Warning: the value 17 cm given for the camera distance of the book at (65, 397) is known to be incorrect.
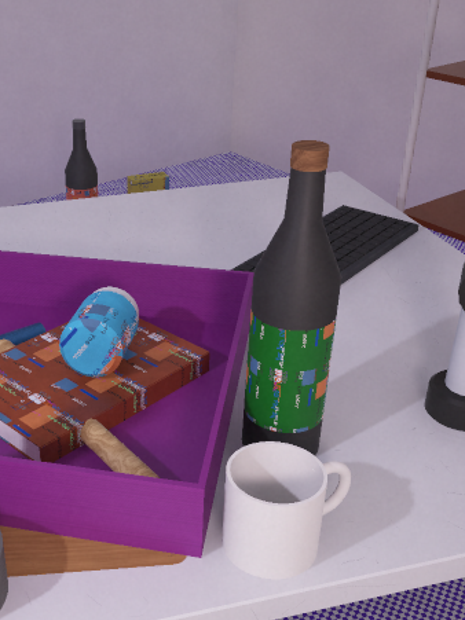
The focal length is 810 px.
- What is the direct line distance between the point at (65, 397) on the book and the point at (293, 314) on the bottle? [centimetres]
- ~26 cm
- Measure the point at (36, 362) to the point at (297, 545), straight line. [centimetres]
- approx 37 cm
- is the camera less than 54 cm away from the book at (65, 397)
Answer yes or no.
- no
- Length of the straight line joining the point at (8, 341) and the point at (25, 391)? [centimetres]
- Straight line: 11 cm.
